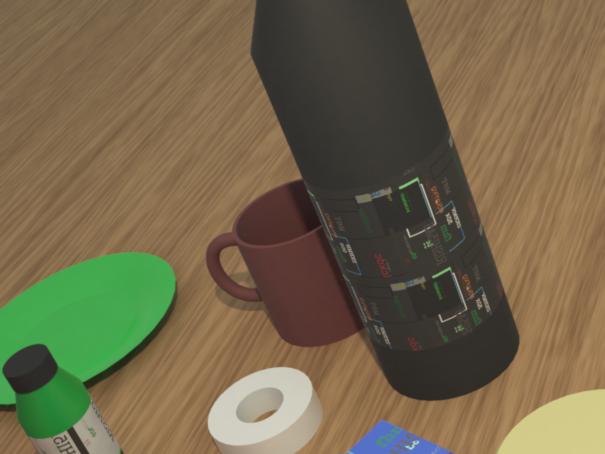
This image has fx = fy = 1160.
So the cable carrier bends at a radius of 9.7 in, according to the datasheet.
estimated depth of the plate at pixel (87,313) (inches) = 36.7
